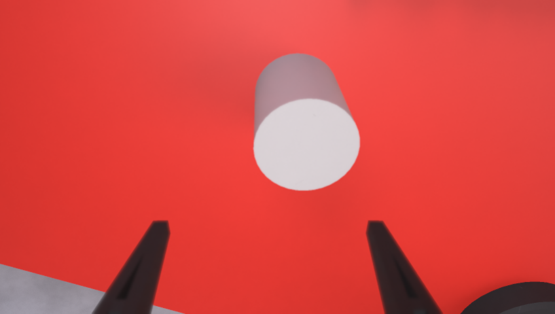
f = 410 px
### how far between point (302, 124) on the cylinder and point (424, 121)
9.2cm

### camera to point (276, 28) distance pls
18.5cm

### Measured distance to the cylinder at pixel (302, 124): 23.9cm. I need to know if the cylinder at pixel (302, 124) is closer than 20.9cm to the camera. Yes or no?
no

